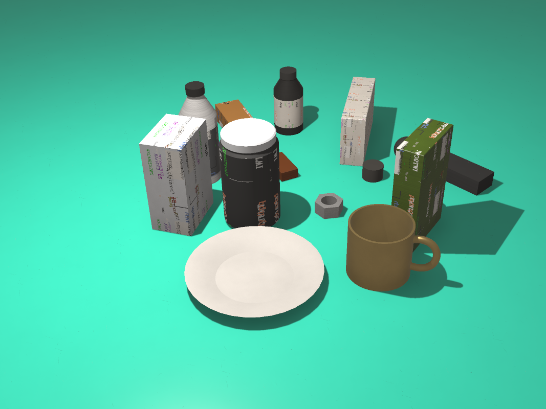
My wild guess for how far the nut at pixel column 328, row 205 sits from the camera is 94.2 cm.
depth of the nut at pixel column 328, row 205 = 107 cm.
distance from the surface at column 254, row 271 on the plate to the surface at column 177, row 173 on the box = 17.5 cm.
